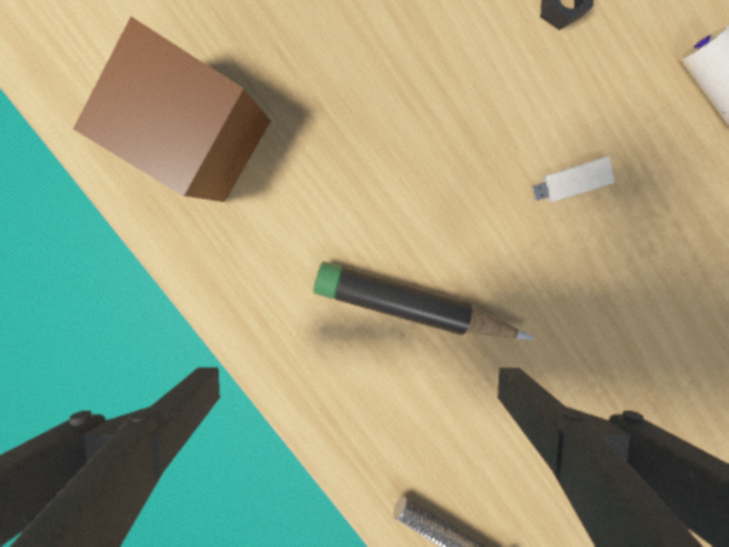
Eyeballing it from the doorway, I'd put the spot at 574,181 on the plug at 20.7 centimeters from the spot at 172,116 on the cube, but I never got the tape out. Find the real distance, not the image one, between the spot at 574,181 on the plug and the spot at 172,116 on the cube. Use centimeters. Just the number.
17.7
